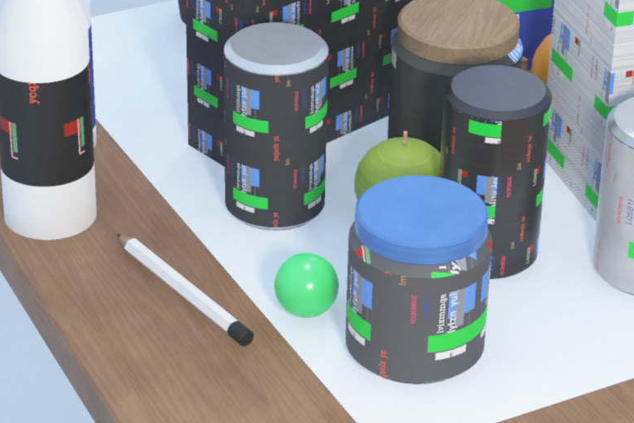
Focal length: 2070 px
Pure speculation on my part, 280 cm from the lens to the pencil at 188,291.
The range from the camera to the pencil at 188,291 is 127.5 cm.
